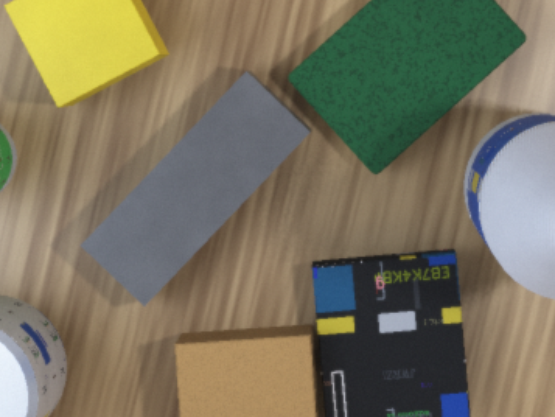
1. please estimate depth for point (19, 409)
Roughly 105.3 cm.
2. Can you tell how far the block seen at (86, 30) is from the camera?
Roughly 109.5 cm.
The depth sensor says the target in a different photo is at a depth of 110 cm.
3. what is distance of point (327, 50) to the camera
Roughly 112 cm.
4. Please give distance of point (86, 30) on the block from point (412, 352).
Roughly 22.6 cm.
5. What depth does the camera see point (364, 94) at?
Roughly 112.1 cm.
